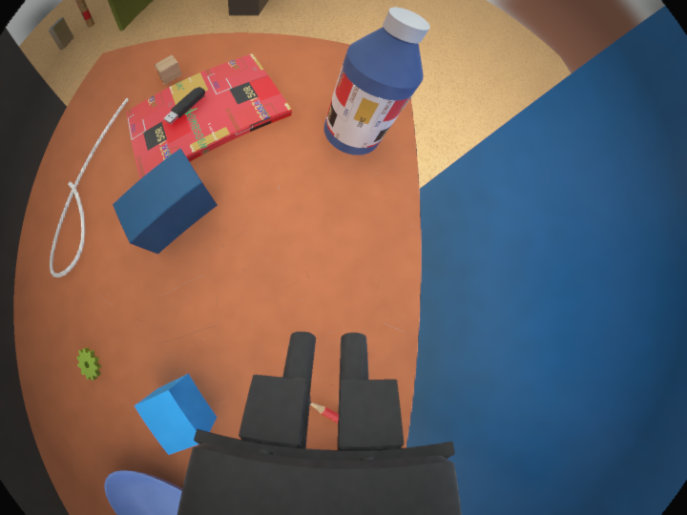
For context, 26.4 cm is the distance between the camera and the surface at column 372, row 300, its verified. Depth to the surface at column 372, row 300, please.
Based on your figure, 26.4 cm.
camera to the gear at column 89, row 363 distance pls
The depth is 16.7 cm.
